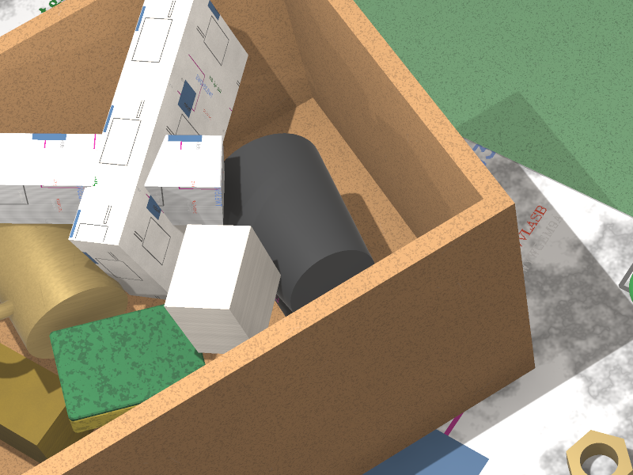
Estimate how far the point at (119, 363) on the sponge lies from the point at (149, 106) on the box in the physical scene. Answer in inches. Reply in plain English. Somewhere around 6.4in.
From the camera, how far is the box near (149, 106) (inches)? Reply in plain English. Maybe 39.9in.
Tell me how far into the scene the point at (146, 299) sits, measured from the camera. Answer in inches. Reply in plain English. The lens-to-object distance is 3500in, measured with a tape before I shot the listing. About 47.1in, going by the photo. Is 3500in a typo?
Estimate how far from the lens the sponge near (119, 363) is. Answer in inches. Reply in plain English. Roughly 40.2in from the viewpoint.
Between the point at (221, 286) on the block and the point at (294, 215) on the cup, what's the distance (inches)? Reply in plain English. Straight line: 3.6in.
